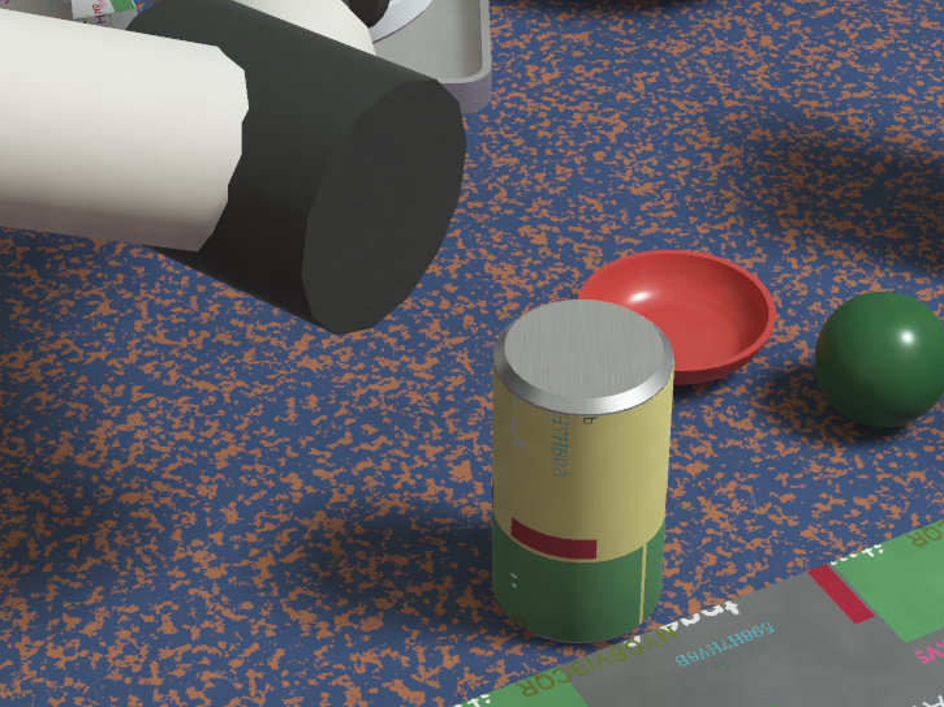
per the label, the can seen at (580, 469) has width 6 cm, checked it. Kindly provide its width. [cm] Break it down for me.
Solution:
Physical size = 6.0 cm (your figure)
No estimate is needed, so the answer is 6.0 cm.
